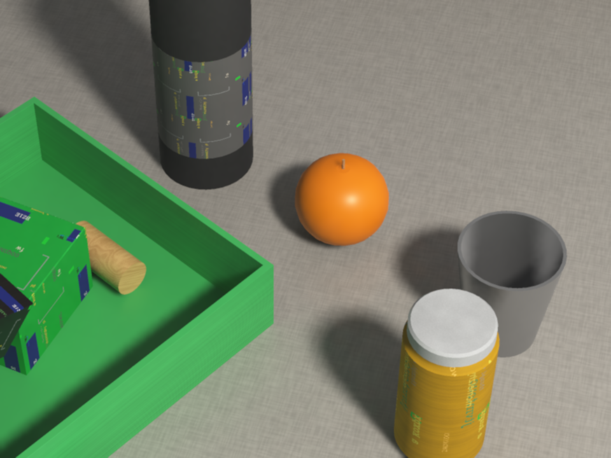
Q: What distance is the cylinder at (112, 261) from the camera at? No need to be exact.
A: Looks like 138 centimetres.
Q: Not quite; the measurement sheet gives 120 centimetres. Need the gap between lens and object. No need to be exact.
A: The depth is 120 centimetres.
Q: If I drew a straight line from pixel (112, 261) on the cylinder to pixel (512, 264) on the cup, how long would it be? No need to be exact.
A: It comes to 30 centimetres.
